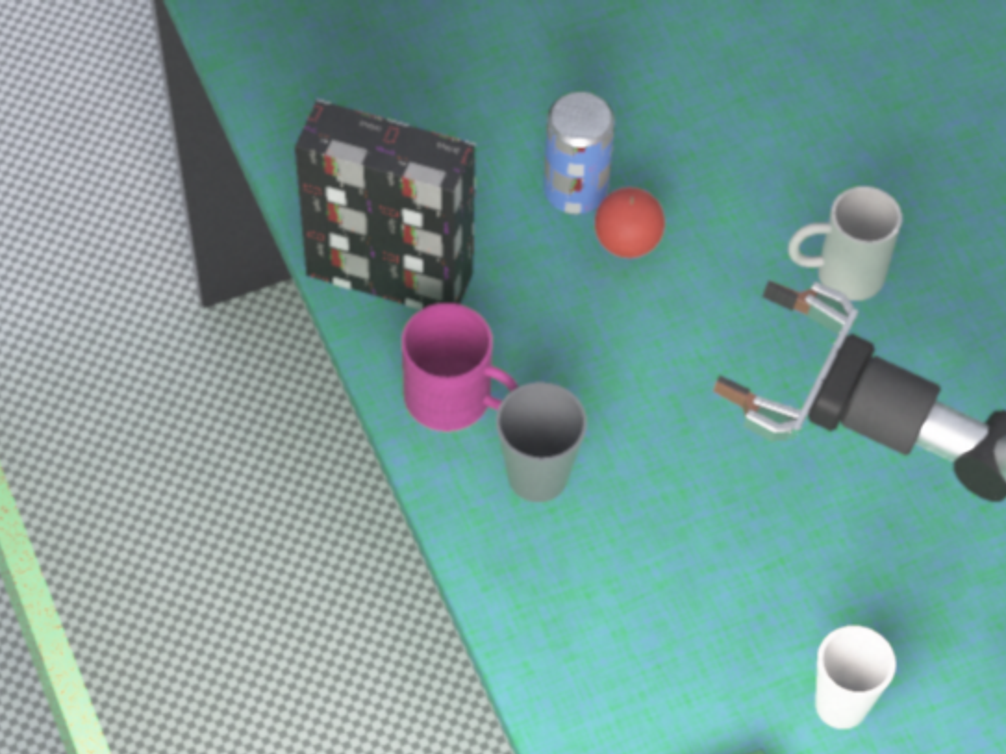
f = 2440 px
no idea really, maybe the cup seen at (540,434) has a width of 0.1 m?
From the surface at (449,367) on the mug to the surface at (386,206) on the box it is 0.19 m.
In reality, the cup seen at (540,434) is 0.08 m wide.
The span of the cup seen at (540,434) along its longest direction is 0.11 m.
